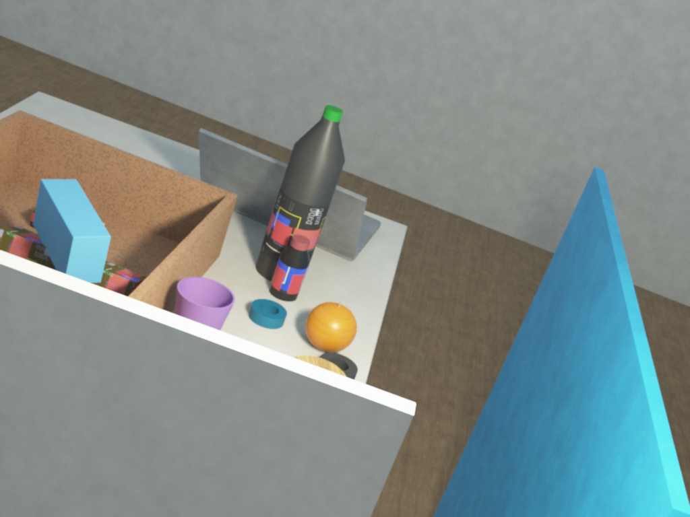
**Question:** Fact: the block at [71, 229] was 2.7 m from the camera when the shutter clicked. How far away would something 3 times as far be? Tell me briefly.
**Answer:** That comes to 8.1 m.

